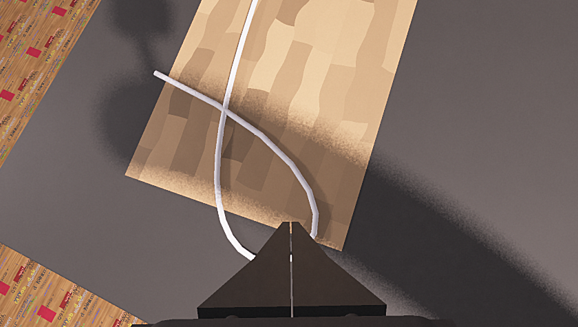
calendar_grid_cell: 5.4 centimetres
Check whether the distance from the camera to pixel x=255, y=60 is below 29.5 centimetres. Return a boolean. False
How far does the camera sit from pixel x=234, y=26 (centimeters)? Roughly 40.8 centimetres from the viewpoint.
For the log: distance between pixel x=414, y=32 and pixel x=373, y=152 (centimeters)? Around 15.3 centimetres.
